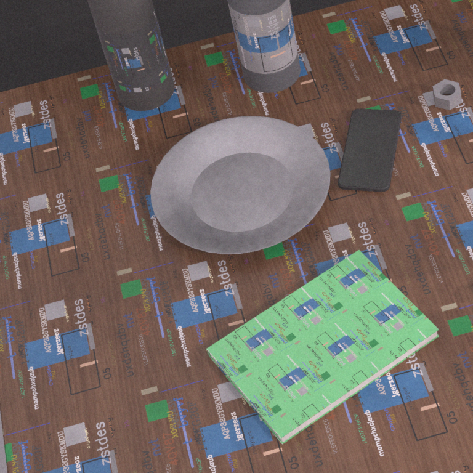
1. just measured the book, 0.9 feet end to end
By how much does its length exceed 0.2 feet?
0.7 feet
